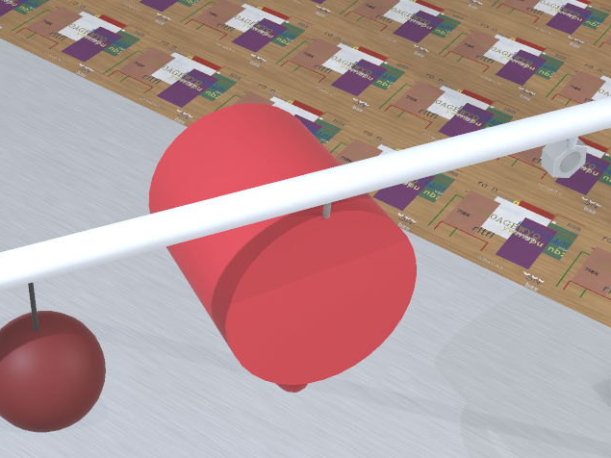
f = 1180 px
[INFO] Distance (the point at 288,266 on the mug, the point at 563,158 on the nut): 12.4 cm
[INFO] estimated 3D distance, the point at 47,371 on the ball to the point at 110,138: 58.3 cm
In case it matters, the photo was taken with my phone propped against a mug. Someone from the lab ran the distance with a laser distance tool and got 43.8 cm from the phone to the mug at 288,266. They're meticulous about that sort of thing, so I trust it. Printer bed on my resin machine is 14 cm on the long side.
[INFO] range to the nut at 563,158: 47.4 cm
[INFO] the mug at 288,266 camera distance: 43.8 cm
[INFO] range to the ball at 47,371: 39.7 cm
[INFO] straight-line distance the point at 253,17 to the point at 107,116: 163.6 cm
